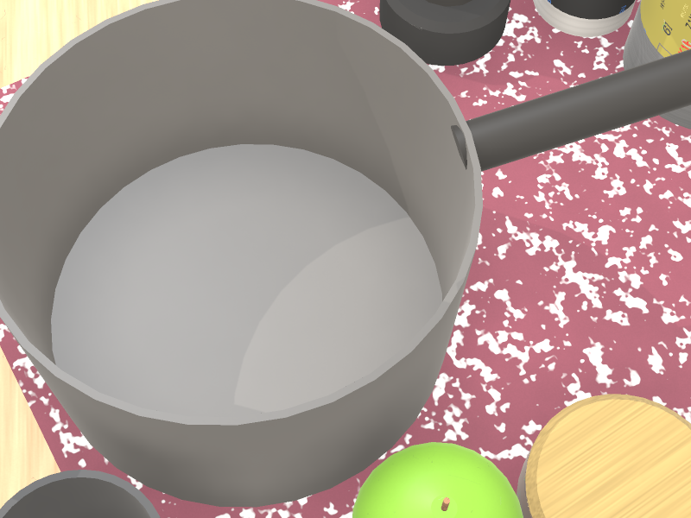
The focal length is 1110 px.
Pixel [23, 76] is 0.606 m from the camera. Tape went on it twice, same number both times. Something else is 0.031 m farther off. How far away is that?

0.637 m

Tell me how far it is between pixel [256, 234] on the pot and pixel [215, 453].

Approx. 0.158 m

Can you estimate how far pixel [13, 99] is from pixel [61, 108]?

Approx. 0.034 m

